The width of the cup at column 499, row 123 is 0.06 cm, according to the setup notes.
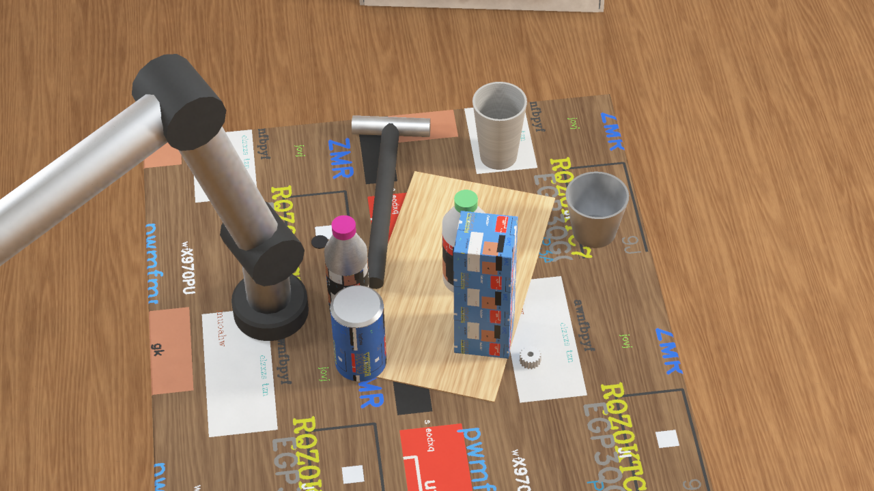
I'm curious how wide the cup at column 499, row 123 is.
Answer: 0.06 cm can't be right. It looks like about 0.06 m.
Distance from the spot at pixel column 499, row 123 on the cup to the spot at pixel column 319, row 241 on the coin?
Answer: approximately 0.29 m
